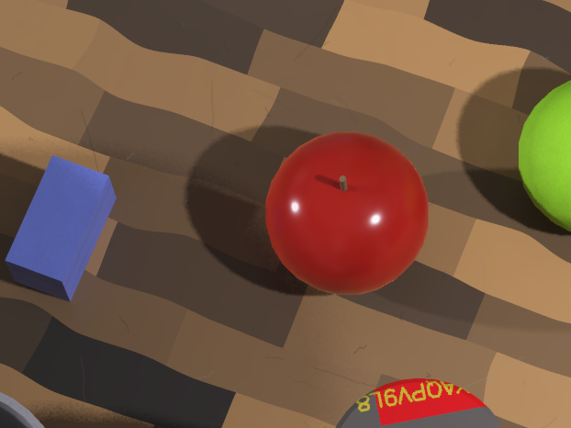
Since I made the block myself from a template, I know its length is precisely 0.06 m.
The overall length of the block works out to 0.06 m.
